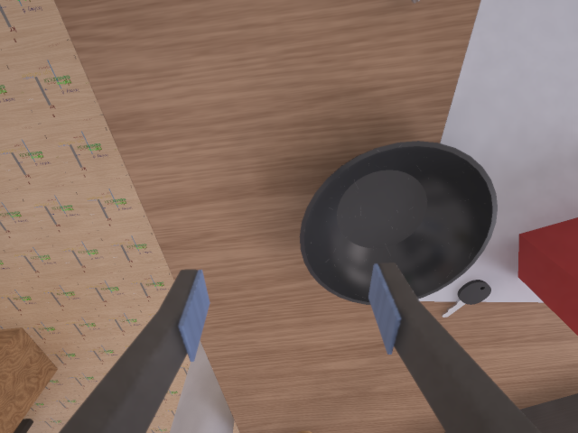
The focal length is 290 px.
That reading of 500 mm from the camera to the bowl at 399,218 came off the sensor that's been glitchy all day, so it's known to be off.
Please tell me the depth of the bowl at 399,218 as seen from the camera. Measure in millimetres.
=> 232 mm
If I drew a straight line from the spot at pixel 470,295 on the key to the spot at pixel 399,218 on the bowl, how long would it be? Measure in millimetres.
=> 119 mm
